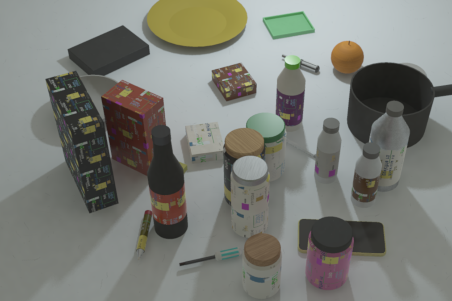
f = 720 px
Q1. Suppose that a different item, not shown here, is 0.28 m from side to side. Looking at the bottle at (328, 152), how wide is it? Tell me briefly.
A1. It's about 0.04 m across.

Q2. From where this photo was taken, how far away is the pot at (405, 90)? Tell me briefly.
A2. Roughly 1.53 m from the viewpoint.

